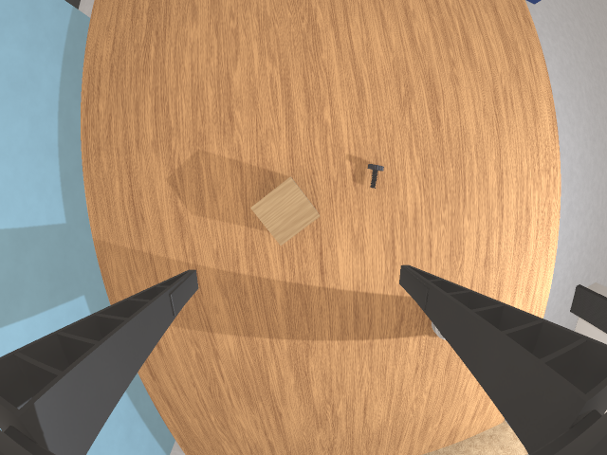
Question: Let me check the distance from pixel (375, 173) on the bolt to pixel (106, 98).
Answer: 48.6 centimetres

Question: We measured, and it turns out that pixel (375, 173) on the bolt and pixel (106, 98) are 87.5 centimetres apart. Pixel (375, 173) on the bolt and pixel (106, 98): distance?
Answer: 87.5 centimetres

